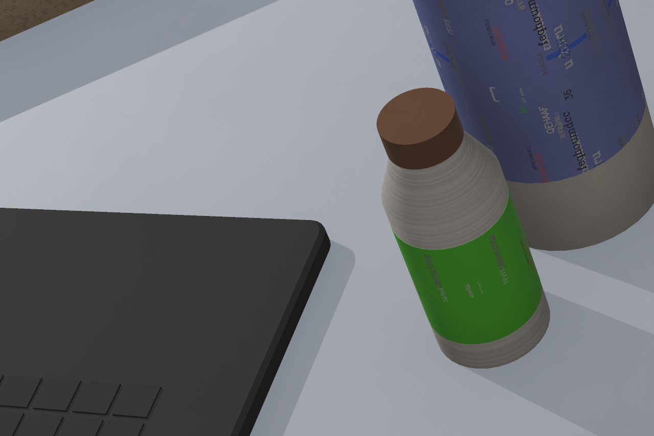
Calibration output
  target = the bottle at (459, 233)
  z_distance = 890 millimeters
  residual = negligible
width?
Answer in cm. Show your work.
Distance from the camera ≈ 89.0 cm (your figure)
Edges: (399, 248), (514, 207)
Span in pixels = √((514 - 399)² + (248 - 207)²) = 122 px
Focal length ≈ 2340 px
Actual span = distance from the camera × span in pixels / focal length = 89.0 × 122 / 2340 = 4.6 cm
